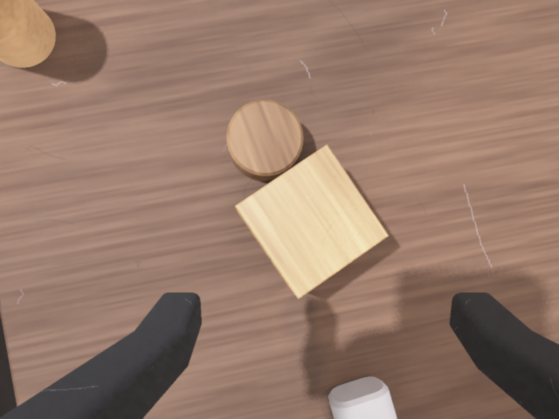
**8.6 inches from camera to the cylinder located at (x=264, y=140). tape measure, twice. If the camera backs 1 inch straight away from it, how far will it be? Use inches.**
That comes to 9.6 inches.

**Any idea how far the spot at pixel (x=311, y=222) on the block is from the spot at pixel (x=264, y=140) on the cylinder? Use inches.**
Going straight from the spot at pixel (x=311, y=222) on the block to the spot at pixel (x=264, y=140) on the cylinder covers 1.9 inches.

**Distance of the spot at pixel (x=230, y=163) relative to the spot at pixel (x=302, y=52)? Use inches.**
Measured in 3D, the distance from the spot at pixel (x=302, y=52) to the spot at pixel (x=230, y=163) is 2.7 inches.

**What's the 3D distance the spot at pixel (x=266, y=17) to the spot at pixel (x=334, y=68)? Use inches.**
Taking depth into account, the spot at pixel (x=266, y=17) and the spot at pixel (x=334, y=68) are 1.7 inches apart.

